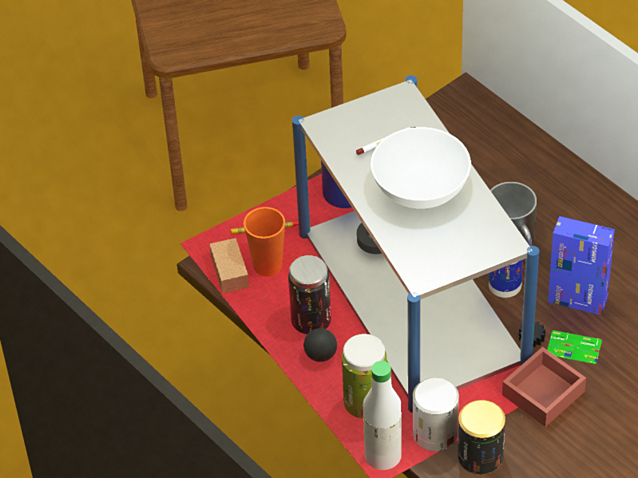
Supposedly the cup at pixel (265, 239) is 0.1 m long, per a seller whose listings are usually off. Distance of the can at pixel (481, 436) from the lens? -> Along the camera's viewing axis, the can at pixel (481, 436) is 3.49 m out.
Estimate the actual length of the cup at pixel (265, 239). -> Along its longest axis, the cup at pixel (265, 239) measures 0.12 m.
